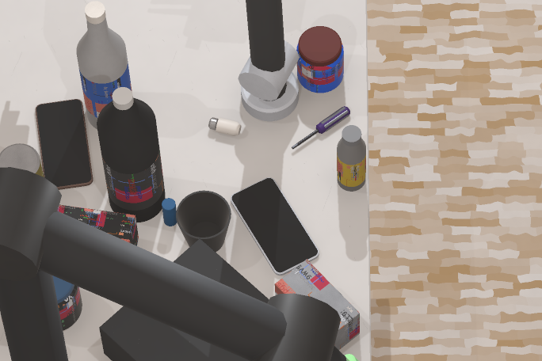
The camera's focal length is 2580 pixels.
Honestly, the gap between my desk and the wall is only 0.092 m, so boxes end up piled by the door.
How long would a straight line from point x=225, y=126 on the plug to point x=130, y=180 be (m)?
0.24 m
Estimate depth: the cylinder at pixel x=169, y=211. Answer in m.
3.97 m
